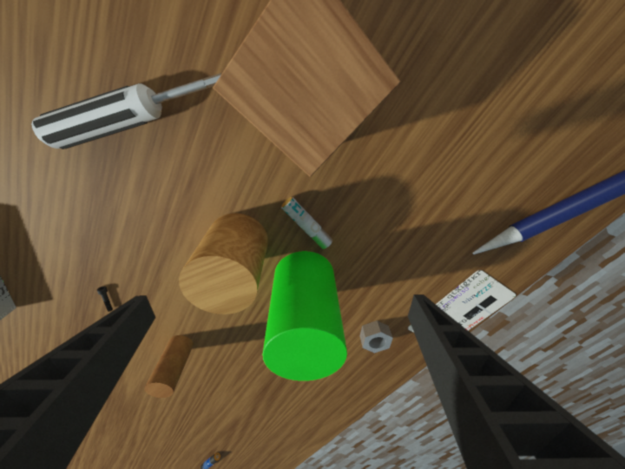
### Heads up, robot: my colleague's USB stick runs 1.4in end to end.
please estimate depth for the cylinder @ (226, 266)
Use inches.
Roughly 5.4in.

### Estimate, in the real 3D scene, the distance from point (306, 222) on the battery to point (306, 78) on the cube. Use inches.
Roughly 3.6in.

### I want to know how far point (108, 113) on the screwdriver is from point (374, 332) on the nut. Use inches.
Roughly 9.5in.

